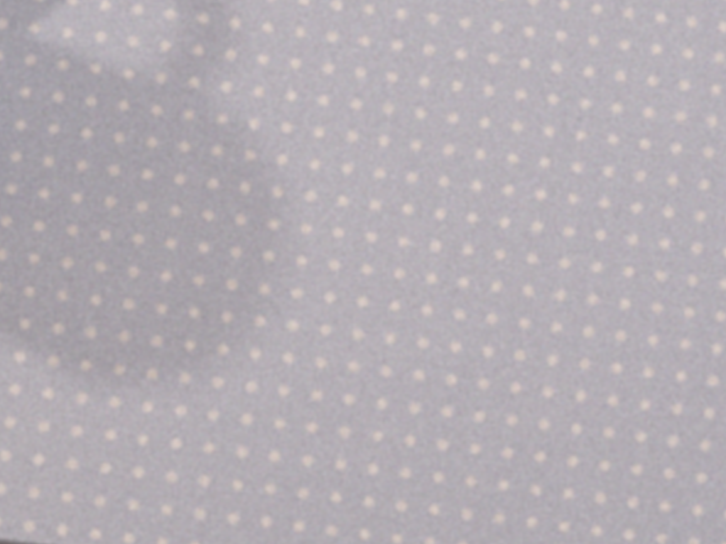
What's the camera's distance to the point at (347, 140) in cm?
Roughly 33.2 cm.
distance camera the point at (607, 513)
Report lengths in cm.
Close to 31.7 cm.
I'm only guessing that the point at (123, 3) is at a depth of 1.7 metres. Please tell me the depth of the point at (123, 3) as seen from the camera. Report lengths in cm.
34 cm from the camera.
